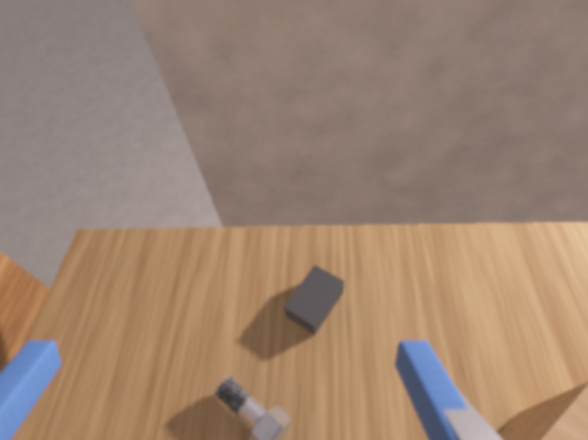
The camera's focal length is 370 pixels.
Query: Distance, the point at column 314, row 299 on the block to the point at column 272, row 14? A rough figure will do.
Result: About 41 cm.
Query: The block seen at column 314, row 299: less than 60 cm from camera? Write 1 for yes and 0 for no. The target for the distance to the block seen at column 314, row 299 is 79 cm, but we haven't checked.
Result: 1.
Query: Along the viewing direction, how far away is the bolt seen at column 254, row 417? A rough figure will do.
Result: About 22 cm.
